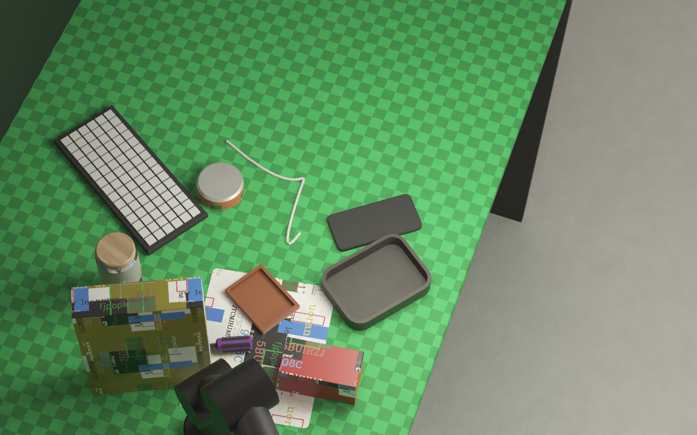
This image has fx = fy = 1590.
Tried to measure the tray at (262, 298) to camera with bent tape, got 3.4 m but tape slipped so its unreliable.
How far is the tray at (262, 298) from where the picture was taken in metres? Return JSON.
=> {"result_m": 2.77}
